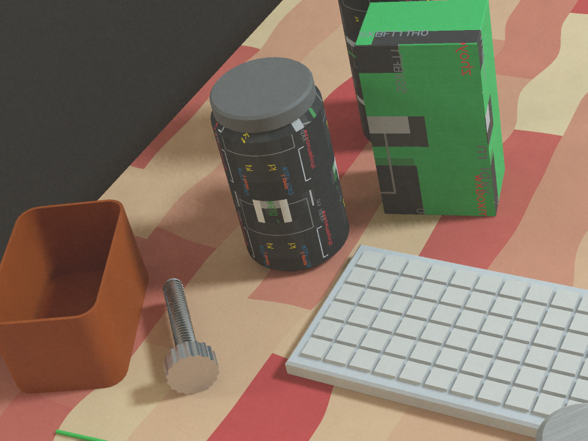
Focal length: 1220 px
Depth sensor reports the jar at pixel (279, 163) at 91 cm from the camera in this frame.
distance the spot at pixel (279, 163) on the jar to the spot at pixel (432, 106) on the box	12.7 cm
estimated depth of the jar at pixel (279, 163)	91 cm
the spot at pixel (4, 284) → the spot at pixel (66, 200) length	66.1 cm
